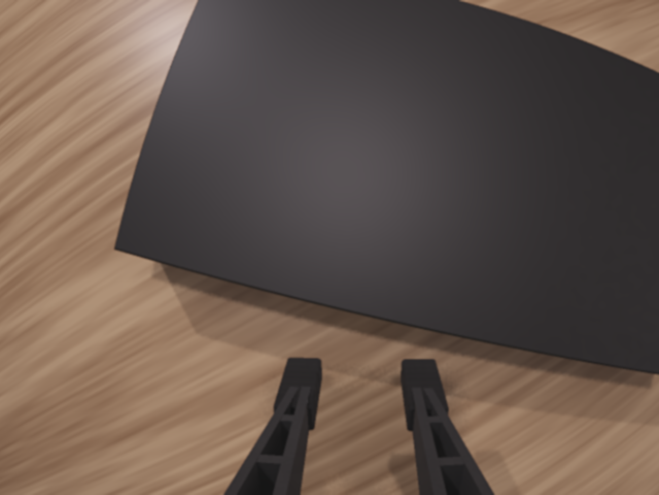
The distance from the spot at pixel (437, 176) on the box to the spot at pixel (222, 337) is 0.103 m.
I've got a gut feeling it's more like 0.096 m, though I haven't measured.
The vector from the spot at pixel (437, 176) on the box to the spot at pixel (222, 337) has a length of 0.103 m.
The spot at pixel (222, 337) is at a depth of 0.176 m.
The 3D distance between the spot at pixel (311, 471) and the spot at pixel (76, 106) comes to 0.197 m.
